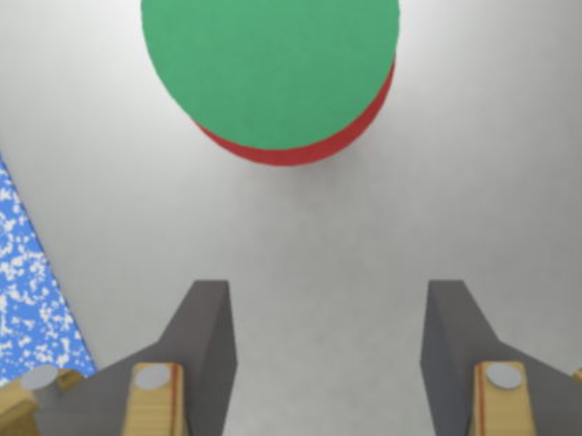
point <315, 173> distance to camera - 210 mm.
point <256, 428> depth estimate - 237 mm.
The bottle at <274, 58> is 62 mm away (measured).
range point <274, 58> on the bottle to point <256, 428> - 211 mm.
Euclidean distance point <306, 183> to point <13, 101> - 116 mm.
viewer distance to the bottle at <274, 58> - 62 mm.
